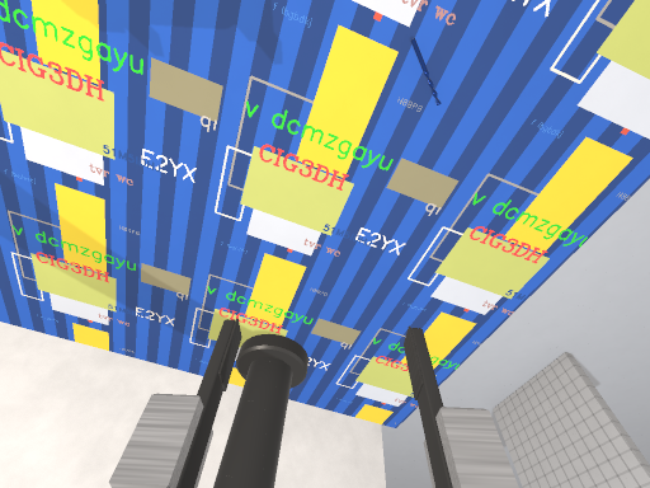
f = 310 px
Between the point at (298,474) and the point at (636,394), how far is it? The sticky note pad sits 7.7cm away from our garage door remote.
185.9cm
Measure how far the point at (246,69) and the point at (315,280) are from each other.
20.2cm
